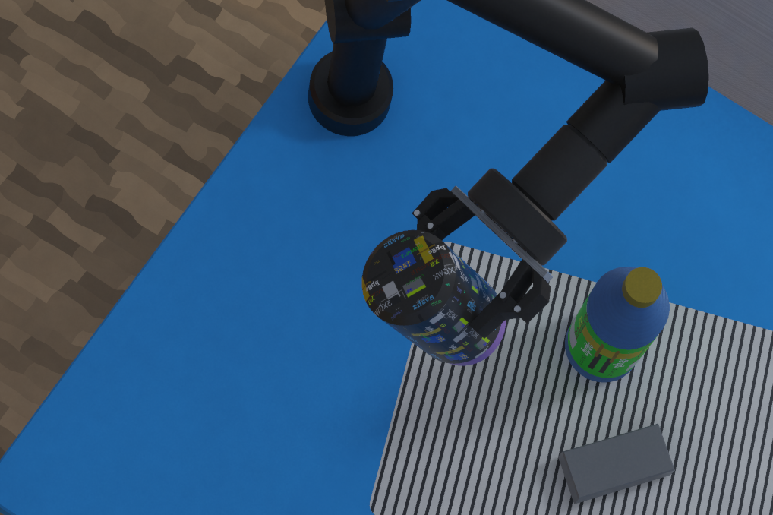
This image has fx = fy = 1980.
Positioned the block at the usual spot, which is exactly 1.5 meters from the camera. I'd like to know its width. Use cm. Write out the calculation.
Distance = 150.0 cm, as given
Opposite edges: (608, 438), (624, 488)
Size in pixels = sqrt((624 - 608)**2 + (488 - 438)**2) = 52 px
Real size = distance * size in pixels / focal length = 150.0 * 52 / 1980 = 3.9 cm
